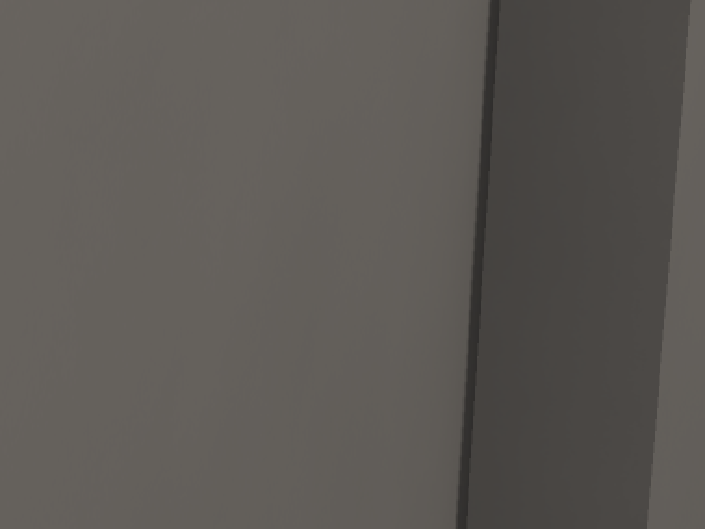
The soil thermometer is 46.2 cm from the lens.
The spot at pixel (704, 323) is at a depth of 64.9 cm.
